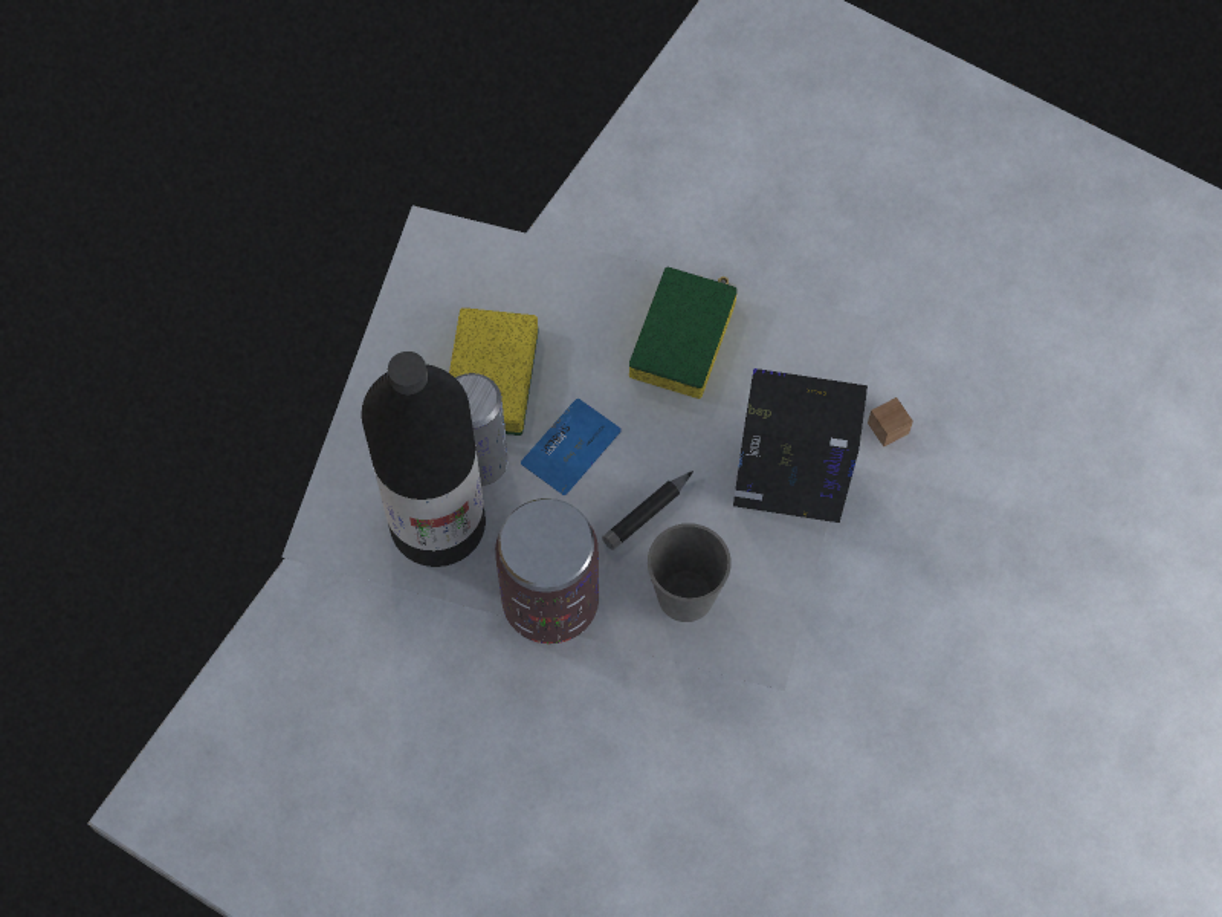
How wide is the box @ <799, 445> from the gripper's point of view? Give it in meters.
0.1m
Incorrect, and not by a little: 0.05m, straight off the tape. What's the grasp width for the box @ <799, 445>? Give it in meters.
0.05m
